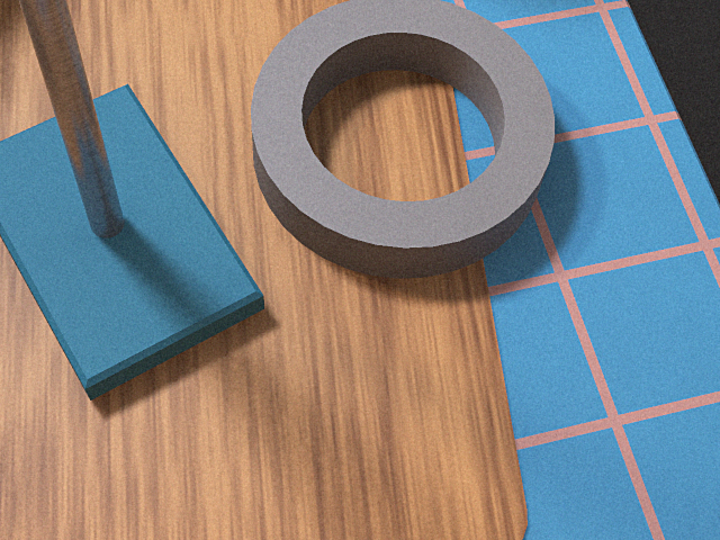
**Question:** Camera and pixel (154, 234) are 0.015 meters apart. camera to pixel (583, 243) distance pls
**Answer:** approx. 0.446 meters

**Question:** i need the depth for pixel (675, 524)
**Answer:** approx. 0.398 meters

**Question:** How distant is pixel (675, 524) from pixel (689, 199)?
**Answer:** approx. 0.13 meters

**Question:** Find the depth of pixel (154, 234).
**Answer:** It looks closer to 0.42 meters, so I'd double-check that 0.015 meters.

